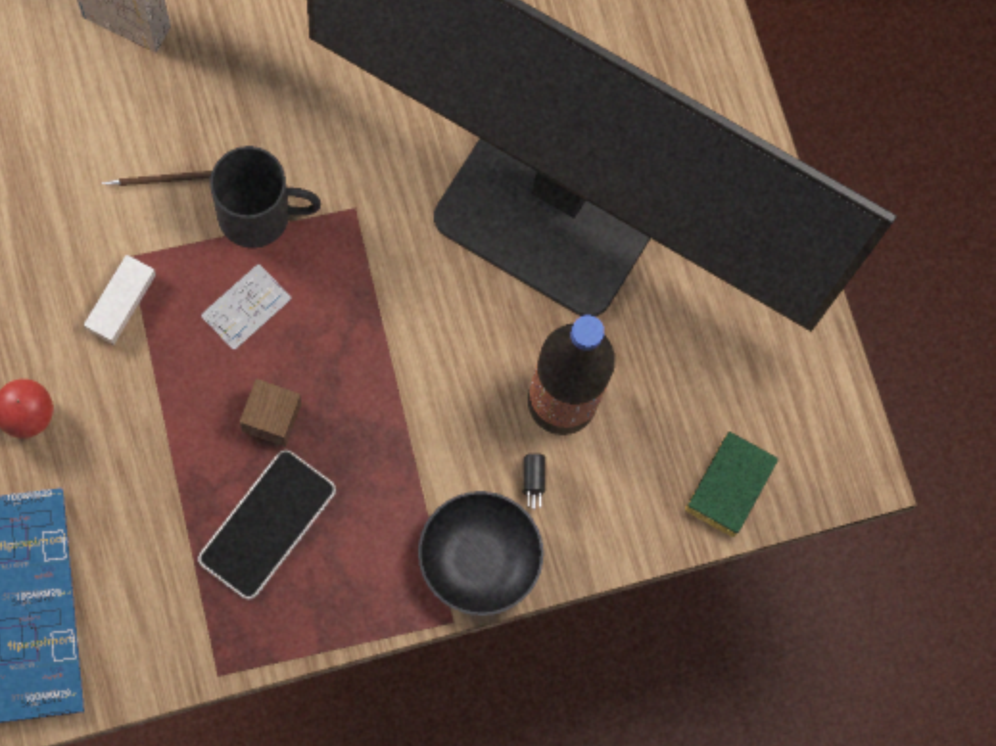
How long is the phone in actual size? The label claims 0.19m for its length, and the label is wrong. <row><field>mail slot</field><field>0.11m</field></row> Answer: The longest visible dimension of the phone is 0.15m.
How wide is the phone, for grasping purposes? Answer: The true width of the phone is 0.07m.
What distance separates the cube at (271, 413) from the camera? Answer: The cube at (271, 413) sits 2.41m from the camera.
